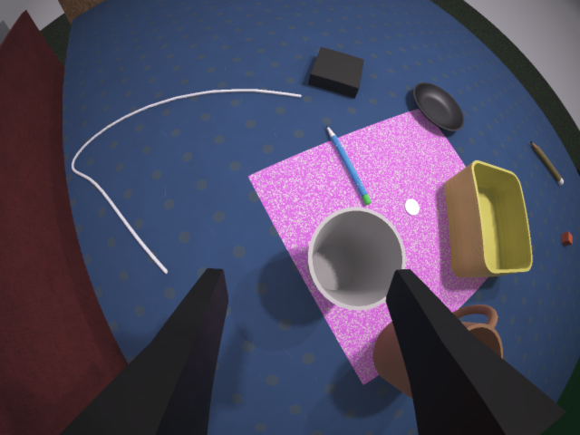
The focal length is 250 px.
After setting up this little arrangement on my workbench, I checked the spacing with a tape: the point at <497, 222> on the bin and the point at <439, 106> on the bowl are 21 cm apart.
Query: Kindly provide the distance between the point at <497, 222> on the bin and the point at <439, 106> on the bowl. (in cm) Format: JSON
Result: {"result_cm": 21}
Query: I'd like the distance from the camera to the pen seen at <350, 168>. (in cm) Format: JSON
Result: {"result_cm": 28.1}
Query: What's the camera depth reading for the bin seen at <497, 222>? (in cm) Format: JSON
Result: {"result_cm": 28.6}
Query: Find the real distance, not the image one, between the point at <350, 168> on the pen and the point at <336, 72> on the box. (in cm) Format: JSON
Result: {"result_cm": 15}
